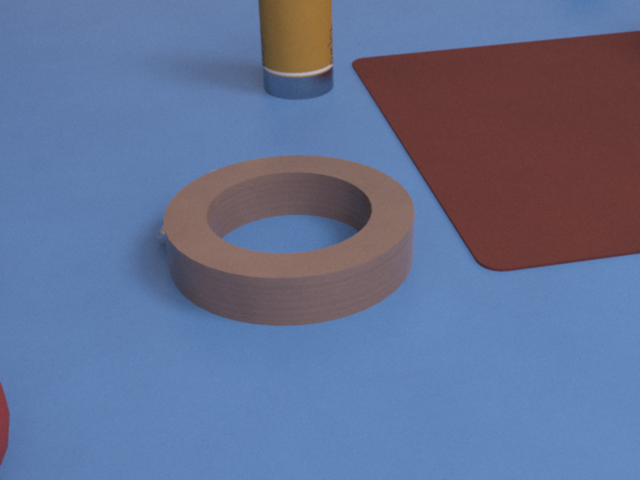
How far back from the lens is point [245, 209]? Approximately 47.7 cm
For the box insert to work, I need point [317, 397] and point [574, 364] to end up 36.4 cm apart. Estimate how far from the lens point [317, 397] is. Approximately 36.7 cm
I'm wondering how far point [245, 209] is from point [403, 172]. Approximately 9.8 cm
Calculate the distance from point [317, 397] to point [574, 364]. Approximately 10.2 cm
